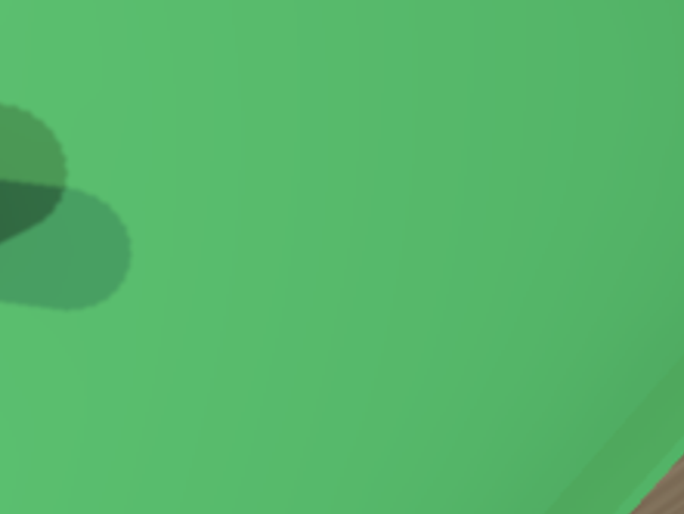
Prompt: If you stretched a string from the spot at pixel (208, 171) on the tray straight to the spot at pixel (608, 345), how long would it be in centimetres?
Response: approx. 8.5 centimeters

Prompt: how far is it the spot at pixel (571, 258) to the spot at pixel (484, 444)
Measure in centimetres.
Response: approx. 4.2 centimeters

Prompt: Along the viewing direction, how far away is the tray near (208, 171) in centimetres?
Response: approx. 18.4 centimeters

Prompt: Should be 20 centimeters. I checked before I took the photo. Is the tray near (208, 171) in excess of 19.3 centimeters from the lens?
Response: yes

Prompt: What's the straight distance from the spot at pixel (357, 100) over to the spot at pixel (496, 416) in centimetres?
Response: approx. 7.7 centimeters

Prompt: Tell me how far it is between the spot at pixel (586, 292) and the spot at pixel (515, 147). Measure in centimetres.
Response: approx. 3.6 centimeters

